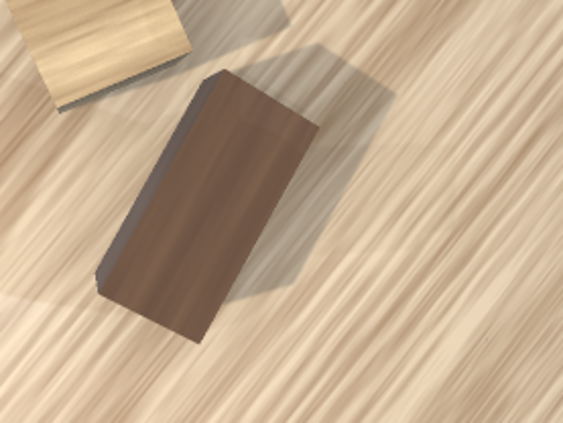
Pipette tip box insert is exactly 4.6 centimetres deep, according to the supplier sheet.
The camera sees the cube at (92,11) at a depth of 26.1 centimetres.
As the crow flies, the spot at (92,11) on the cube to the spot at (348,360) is 17.8 centimetres.
